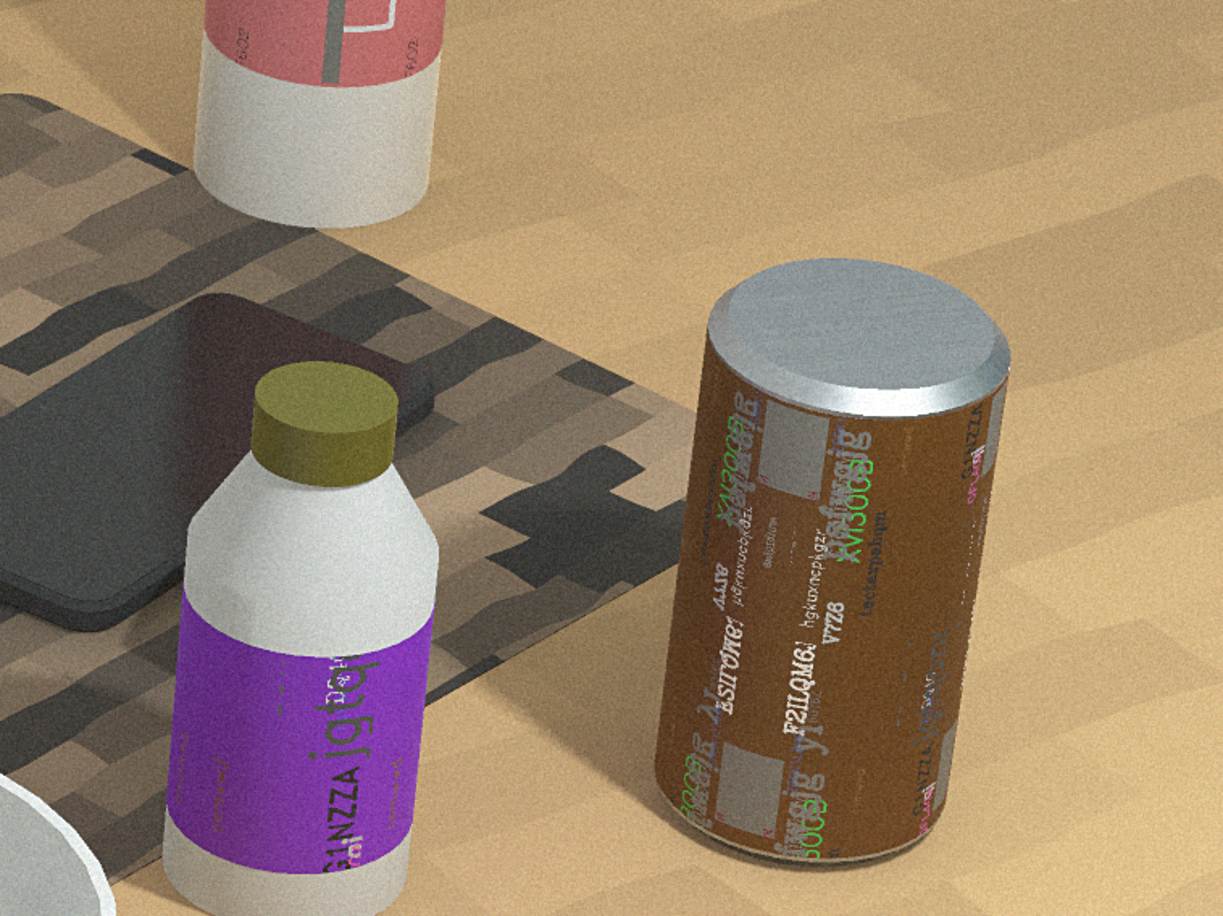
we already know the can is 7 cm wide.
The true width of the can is 7 cm.
